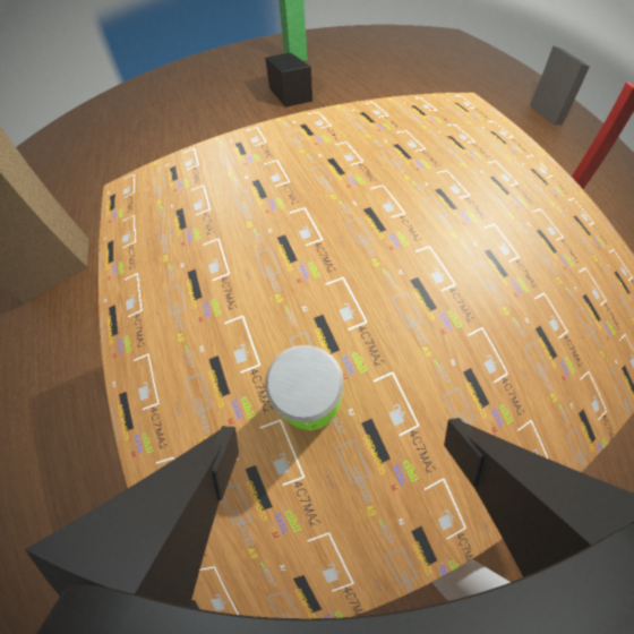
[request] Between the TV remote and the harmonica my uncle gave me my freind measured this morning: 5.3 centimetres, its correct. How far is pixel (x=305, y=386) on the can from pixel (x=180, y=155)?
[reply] Approximately 62.1 centimetres.
